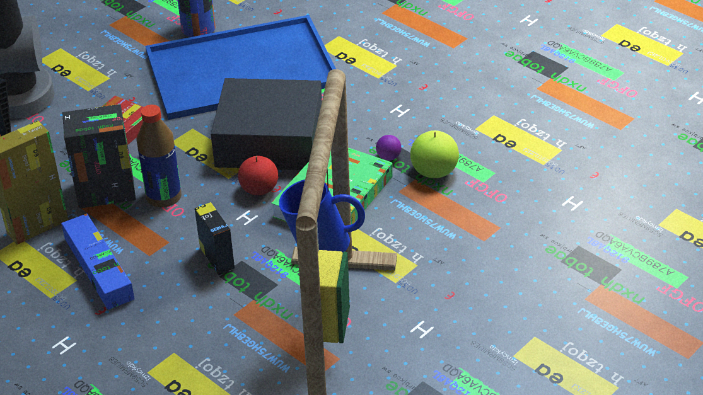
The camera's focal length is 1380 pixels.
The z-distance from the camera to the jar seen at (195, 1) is 8 ft.
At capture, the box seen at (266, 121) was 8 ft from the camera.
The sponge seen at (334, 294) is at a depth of 6 ft.
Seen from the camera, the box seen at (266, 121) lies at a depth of 8 ft.
